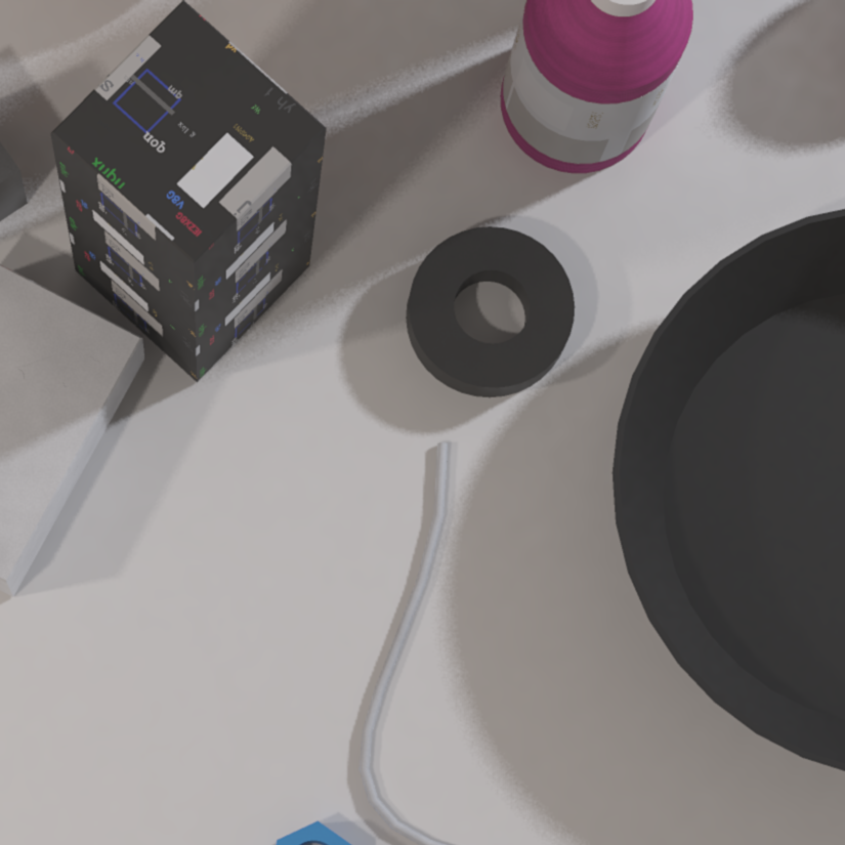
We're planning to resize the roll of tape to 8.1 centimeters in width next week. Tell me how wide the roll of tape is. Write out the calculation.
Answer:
Distance from the camera ≈ 122.7 cm
Edges: (409, 292), (570, 332)
Apparent size = √((570 - 409)² + (332 - 292)²) = 166 px
Focal length ≈ 2910 px
True size = distance from the camera · apparent size / focal length = 122.7 · 166 / 2910 = 7.0 cm
